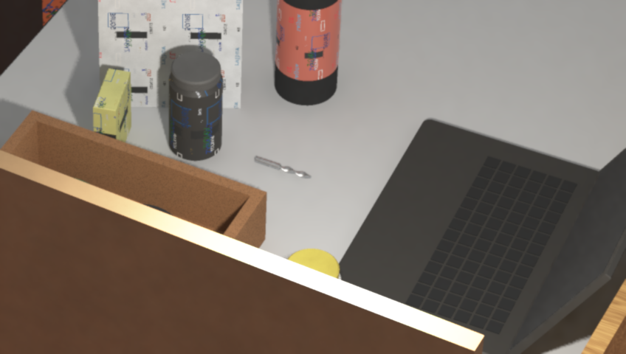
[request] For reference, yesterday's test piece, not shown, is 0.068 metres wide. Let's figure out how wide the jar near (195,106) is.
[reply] Around 0.06 metres
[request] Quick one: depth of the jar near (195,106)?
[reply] Around 3.27 metres
